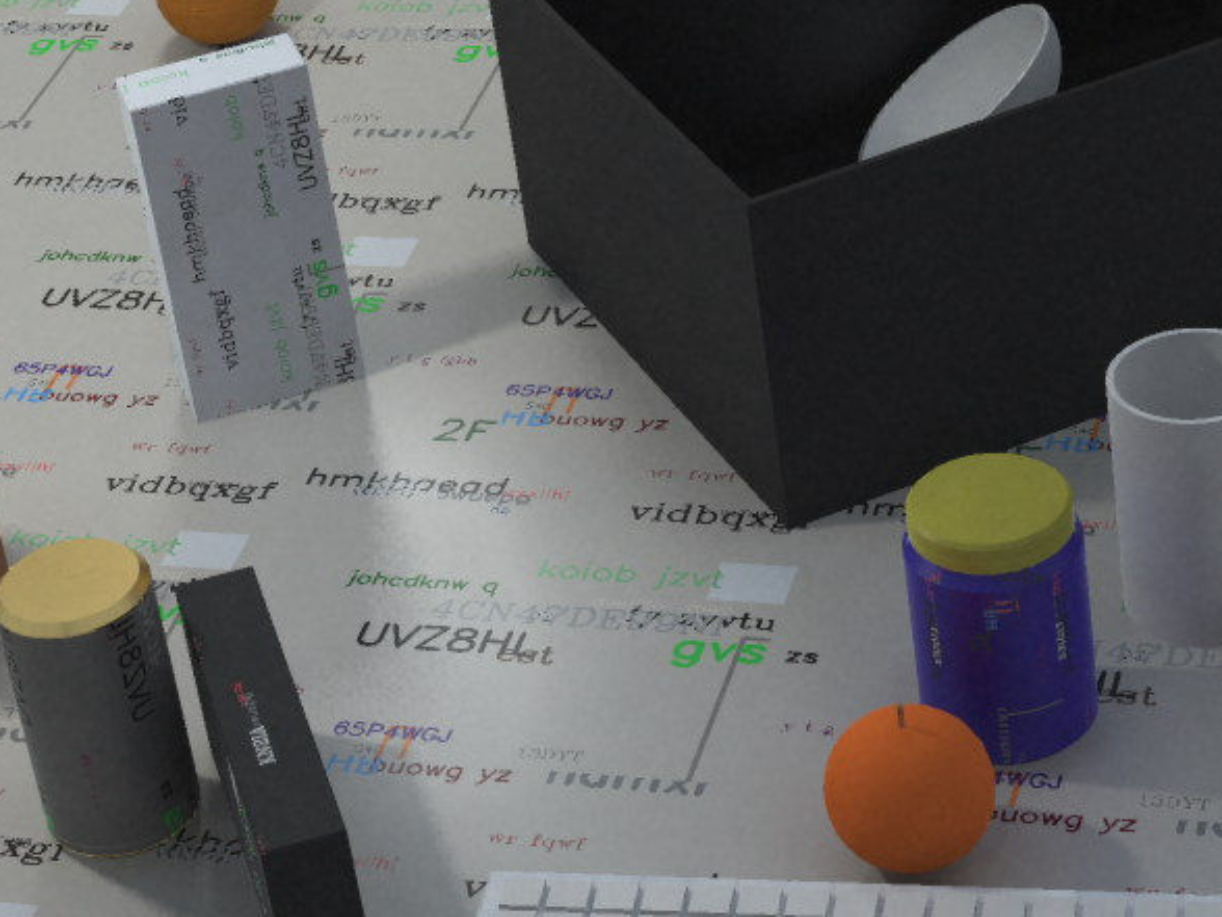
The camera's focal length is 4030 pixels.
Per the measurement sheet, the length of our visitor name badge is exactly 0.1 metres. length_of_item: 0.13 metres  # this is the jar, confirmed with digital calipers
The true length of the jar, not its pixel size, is 0.13 metres.
